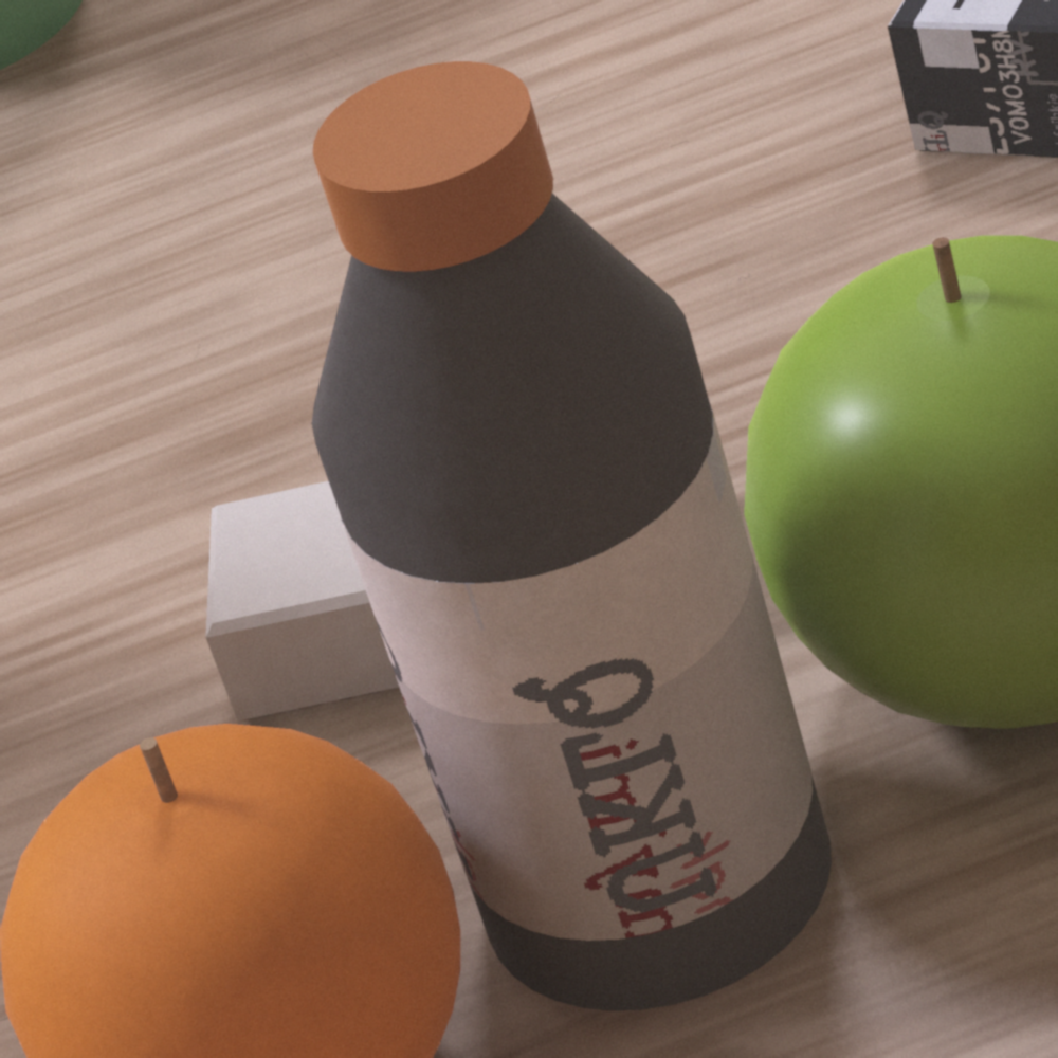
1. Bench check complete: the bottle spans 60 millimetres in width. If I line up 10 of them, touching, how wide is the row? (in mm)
600 millimetres.
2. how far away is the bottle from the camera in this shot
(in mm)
632 millimetres.
